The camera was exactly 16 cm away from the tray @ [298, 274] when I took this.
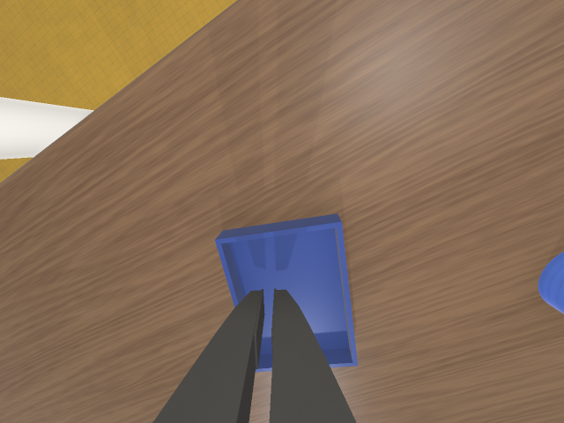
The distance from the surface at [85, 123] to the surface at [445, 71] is 21.4 cm.
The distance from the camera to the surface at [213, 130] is 13.7 cm.
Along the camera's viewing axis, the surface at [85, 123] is 14.2 cm out.
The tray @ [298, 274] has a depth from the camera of 16 cm.
